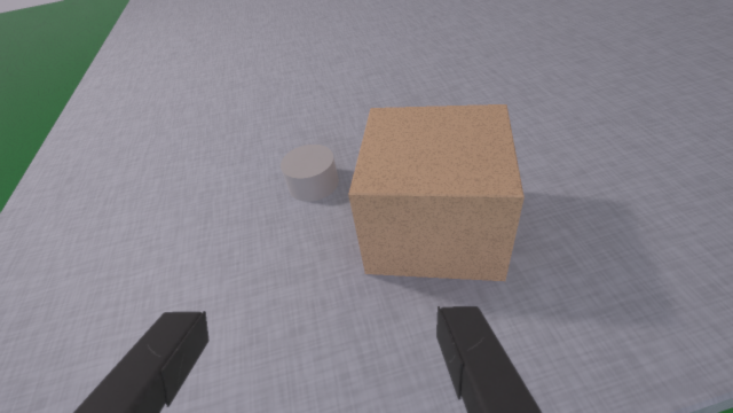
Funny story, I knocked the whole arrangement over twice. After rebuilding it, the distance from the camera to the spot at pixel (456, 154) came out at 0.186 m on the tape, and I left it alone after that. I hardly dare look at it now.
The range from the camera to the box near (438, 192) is 0.17 m.
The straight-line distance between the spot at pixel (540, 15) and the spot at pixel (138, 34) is 0.524 m.
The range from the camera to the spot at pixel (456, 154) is 0.186 m.
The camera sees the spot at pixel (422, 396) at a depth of 0.171 m.
